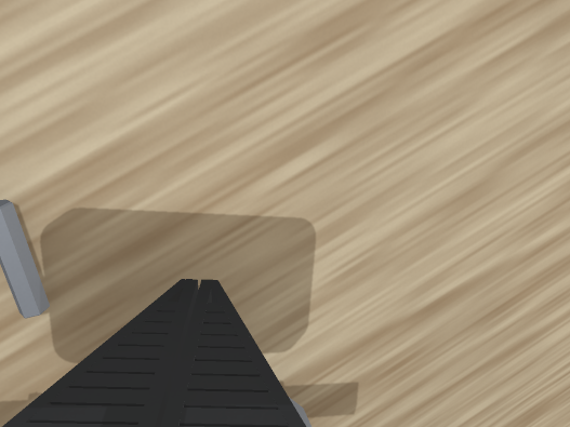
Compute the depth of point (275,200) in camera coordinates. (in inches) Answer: Approx. 5.3 inches.
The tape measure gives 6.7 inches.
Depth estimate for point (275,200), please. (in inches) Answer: 6.7 inches.
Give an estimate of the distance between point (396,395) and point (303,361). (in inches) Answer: Approx. 2.5 inches.
